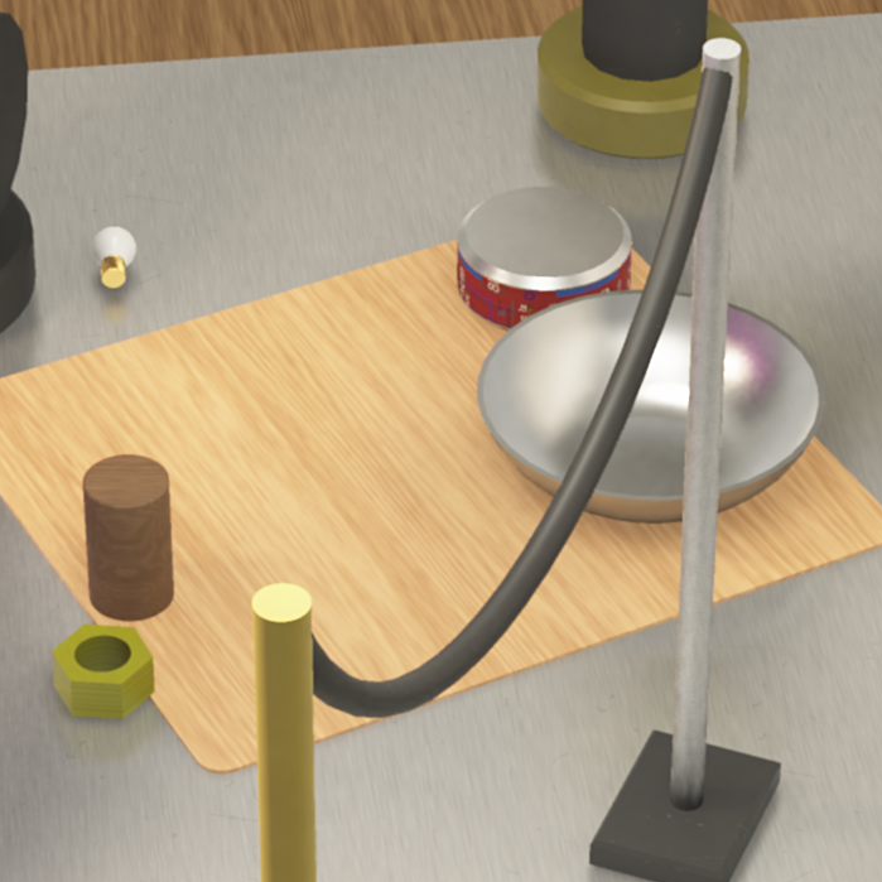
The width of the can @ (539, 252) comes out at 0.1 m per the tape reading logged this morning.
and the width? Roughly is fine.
Width-wise, the can @ (539, 252) comes in at 0.1 m.
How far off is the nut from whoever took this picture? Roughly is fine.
The distance from the camera to the nut is 2.3 m.
